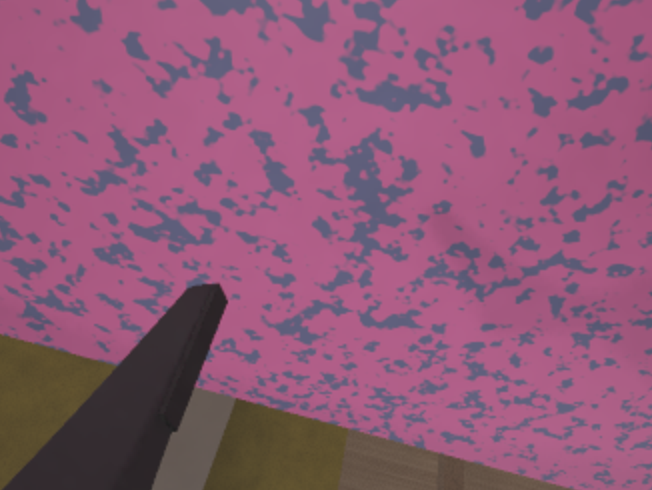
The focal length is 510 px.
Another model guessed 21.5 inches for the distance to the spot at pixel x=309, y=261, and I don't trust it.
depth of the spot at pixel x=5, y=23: 7.4 inches.
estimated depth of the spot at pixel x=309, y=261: 9.5 inches.
